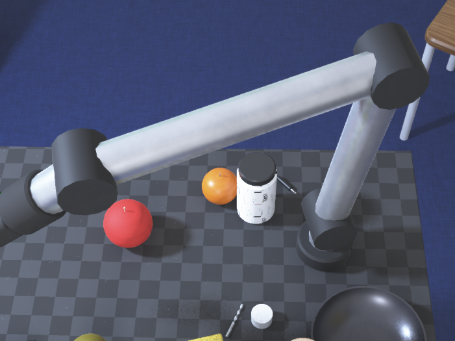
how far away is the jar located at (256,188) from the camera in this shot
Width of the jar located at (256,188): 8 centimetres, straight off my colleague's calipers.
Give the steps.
Actual size = 8.0 cm (your figure)
Endpoints: (237, 188), (275, 188)
Size in pixels = 275 − 237 = 38 px
Focal length ≈ 730 px
Distance = focal length × actual size ÷ size in pixels = 730 × 8.0 ÷ 38 = 153.7 cm
